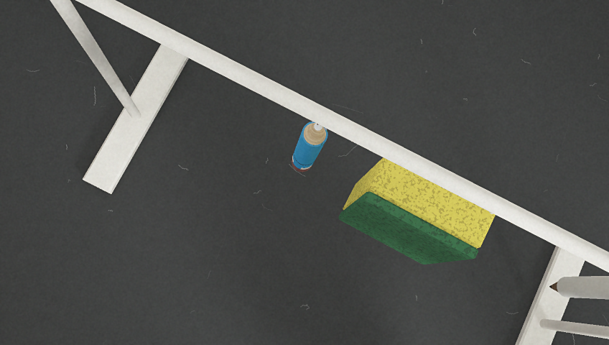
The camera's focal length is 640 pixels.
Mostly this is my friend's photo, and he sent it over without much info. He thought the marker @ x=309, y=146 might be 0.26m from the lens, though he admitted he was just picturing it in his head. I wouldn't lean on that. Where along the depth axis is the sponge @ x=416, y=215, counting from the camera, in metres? 0.359
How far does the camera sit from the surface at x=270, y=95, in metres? 0.343
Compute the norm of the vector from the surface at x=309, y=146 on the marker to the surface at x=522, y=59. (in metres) 0.408
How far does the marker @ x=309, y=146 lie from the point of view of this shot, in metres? 0.388
